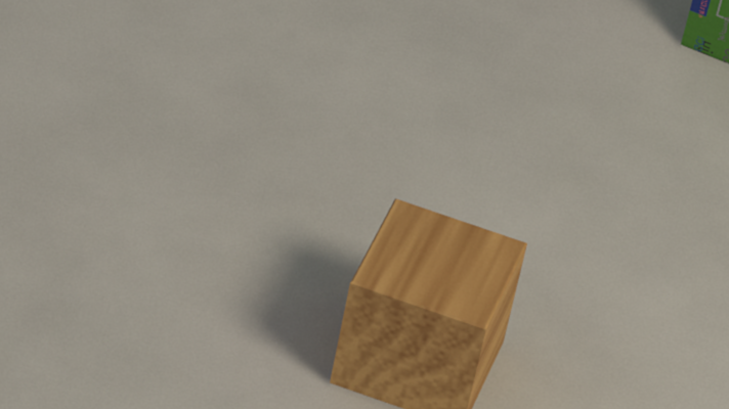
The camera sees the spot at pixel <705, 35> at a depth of 117.6 cm.
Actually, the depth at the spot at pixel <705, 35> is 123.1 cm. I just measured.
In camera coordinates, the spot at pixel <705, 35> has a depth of 123.1 cm.
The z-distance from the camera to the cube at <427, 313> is 106.5 cm.
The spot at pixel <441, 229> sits 108.9 cm from the camera.
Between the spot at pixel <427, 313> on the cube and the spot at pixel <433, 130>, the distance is 13.3 cm.
